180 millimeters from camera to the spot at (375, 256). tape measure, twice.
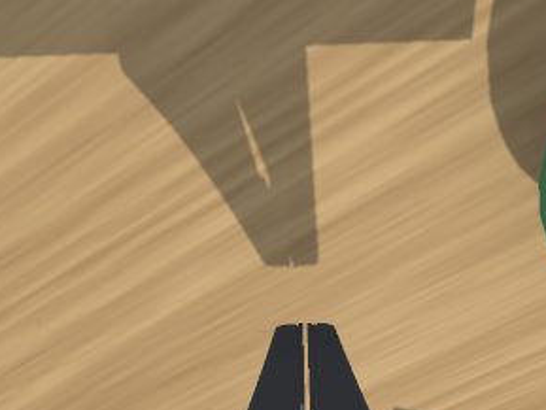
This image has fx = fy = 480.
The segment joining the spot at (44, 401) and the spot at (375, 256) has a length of 160 millimeters.
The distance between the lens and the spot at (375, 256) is 180 millimeters.
